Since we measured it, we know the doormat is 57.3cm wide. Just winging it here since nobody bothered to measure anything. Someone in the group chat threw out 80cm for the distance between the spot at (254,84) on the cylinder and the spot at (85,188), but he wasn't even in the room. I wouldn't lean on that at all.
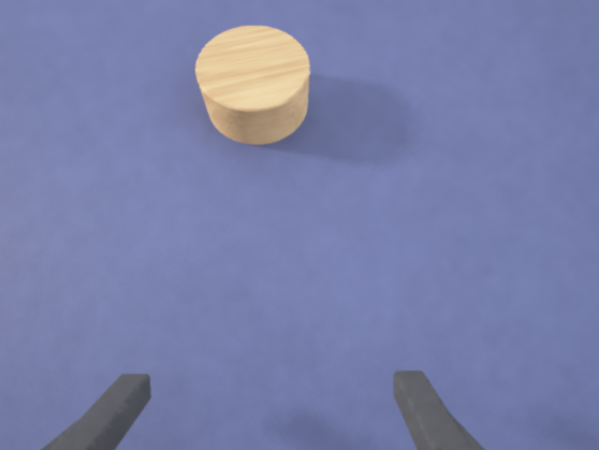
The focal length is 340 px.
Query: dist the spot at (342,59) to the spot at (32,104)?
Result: Roughly 16.6cm in a straight line.
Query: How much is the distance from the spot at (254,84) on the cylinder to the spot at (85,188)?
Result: It's about 9.2cm.
